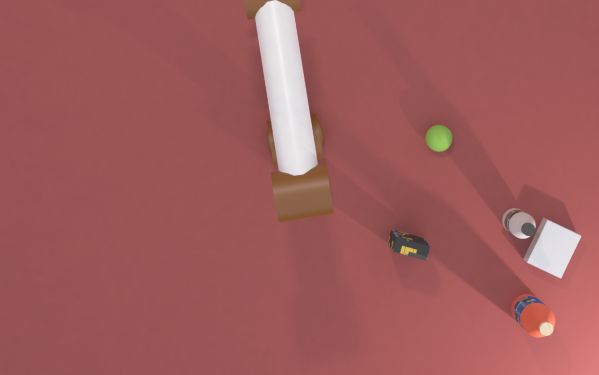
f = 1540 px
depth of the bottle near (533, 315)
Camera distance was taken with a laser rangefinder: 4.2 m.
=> 4.2 m
